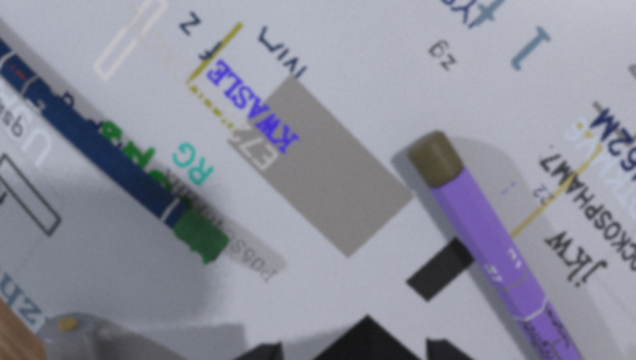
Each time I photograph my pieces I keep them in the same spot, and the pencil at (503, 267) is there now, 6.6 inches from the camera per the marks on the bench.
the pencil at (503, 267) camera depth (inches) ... 6.6
